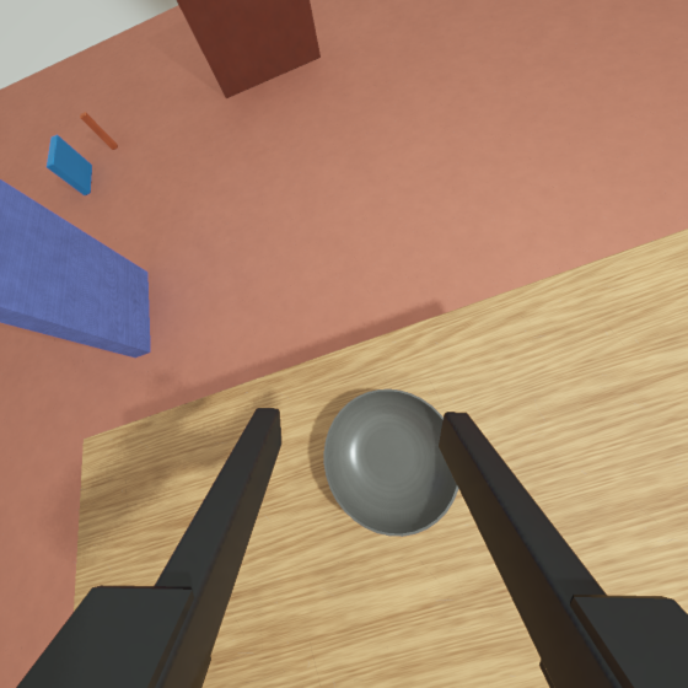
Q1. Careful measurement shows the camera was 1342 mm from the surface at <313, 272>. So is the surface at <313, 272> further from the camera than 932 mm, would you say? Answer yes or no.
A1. yes

